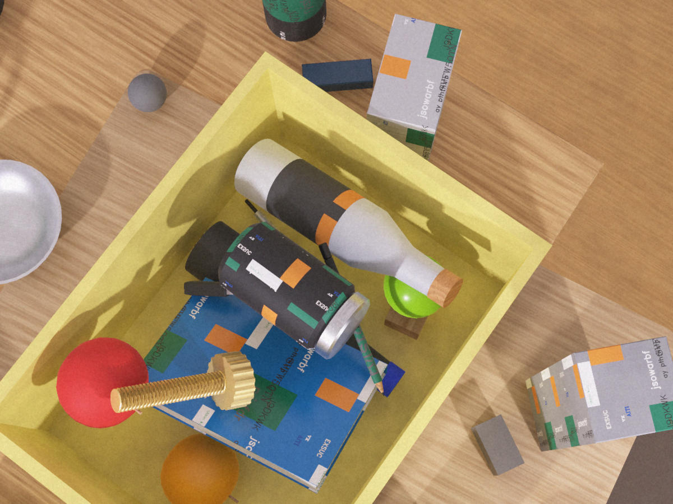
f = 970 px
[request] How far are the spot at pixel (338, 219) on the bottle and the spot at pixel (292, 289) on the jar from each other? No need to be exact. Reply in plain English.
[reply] It's about 10 centimetres.
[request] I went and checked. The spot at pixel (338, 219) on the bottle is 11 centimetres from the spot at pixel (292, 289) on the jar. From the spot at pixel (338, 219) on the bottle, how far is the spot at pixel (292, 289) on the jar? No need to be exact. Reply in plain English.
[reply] Straight line: 11 centimetres.
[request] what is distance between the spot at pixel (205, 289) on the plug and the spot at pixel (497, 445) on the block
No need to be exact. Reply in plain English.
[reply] 35 centimetres
